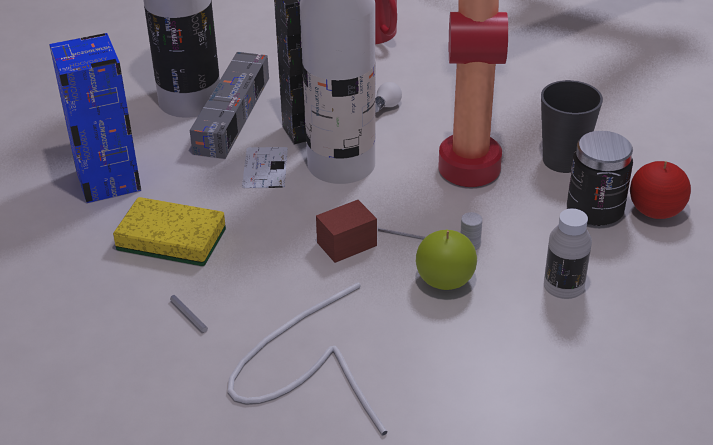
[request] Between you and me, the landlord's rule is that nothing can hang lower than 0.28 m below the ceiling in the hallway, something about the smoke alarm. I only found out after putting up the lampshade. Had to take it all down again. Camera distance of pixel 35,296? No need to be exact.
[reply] 1.3 m
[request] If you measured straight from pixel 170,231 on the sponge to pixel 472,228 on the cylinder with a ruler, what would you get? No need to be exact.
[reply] 0.4 m
